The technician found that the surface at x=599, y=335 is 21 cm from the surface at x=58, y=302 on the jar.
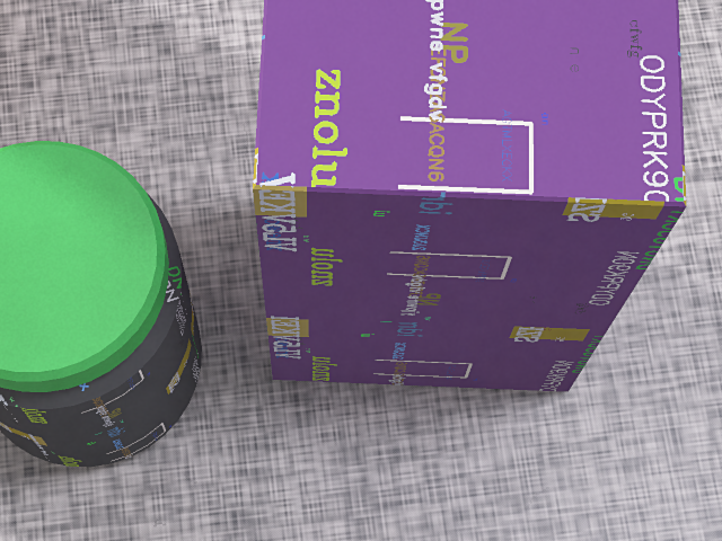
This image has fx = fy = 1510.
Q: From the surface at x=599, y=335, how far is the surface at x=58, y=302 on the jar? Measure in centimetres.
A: From what you told me, 21 cm.
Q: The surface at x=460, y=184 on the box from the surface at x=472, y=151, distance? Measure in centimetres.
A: Straight line: 1.2 cm.
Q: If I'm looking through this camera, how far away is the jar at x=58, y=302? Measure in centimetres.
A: 54 cm.
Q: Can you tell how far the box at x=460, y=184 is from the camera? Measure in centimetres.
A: 46.3 cm from the camera.
